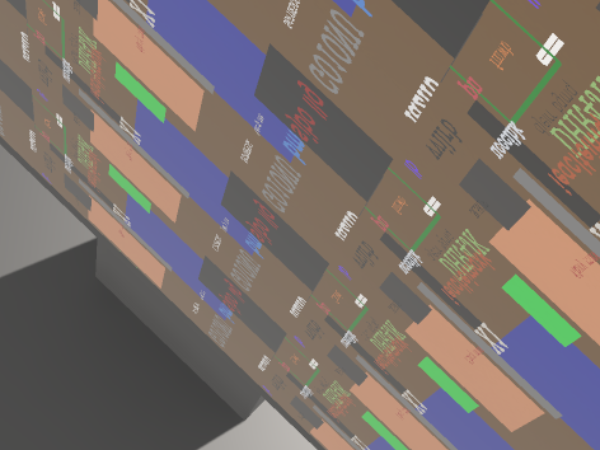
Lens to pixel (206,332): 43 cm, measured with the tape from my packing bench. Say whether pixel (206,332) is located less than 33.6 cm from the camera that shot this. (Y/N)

N

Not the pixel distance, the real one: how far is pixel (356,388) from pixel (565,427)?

8.5 cm

